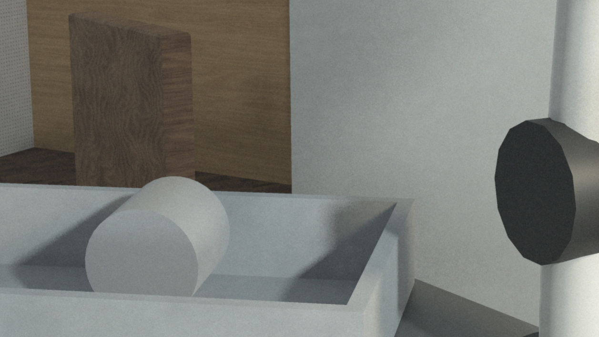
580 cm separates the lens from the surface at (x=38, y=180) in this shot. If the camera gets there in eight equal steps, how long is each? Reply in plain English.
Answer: Going by the figure you gave, it's 72.5 cm.
